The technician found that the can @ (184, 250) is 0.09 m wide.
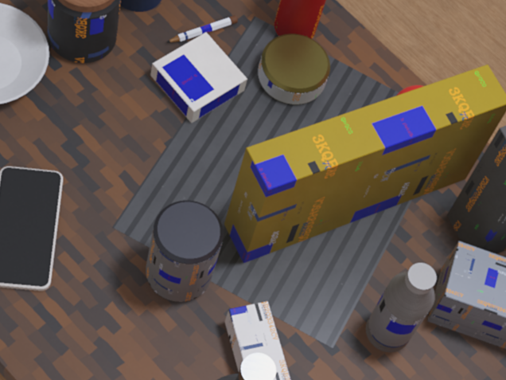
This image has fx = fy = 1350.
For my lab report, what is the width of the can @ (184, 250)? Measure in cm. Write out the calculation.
Actual size ~ 9.0 cm (given)
Answer: 9.0 cm
